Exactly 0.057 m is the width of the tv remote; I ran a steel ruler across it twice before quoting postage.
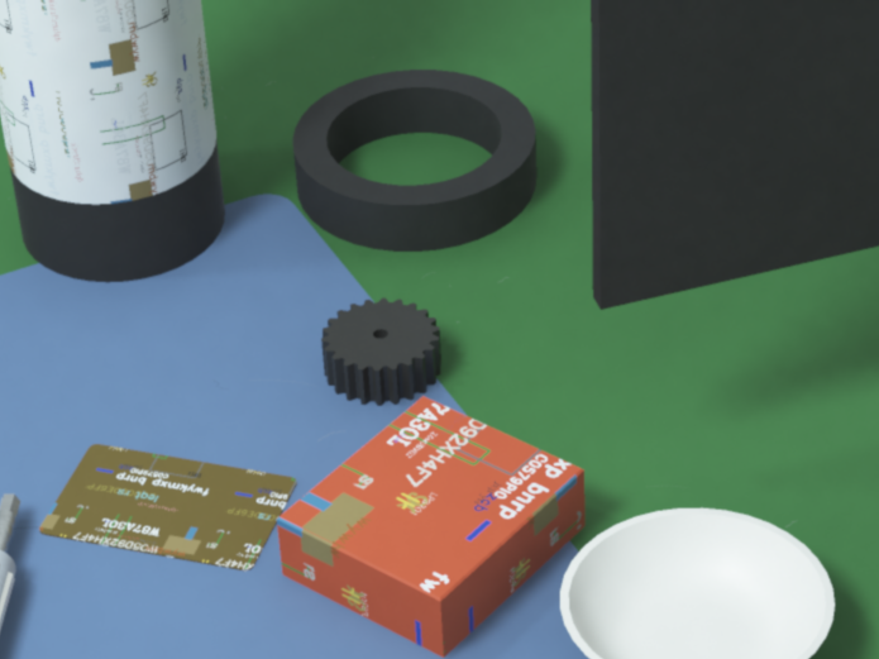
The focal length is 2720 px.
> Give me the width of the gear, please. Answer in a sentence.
The physical width of the gear comes out to 0.046 m.
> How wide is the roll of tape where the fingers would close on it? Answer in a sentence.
The width across the roll of tape works out to 0.103 m.
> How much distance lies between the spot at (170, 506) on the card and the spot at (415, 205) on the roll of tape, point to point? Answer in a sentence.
As the crow flies, the spot at (170, 506) on the card to the spot at (415, 205) on the roll of tape is 0.187 m.
